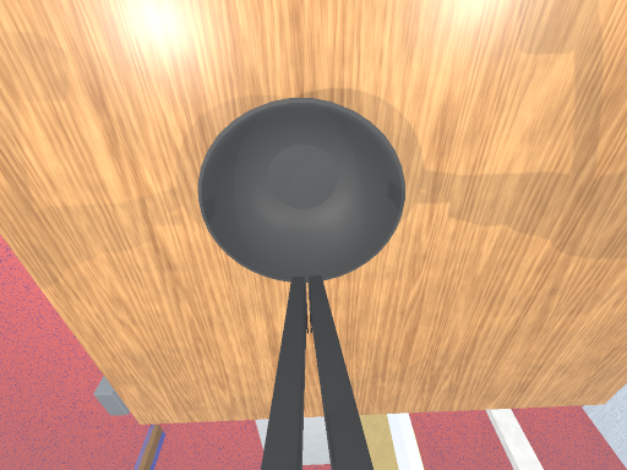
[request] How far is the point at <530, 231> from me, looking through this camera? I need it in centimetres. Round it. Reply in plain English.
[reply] The camera is separated from the point at <530, 231> by 39cm.
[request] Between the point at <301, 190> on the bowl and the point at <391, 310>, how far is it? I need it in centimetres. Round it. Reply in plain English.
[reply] Measured in 3D, the distance from the point at <301, 190> on the bowl to the point at <391, 310> is 24cm.
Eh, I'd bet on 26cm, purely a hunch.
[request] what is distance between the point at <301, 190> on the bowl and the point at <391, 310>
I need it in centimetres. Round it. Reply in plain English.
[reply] The segment joining the point at <301, 190> on the bowl and the point at <391, 310> has a length of 24cm.
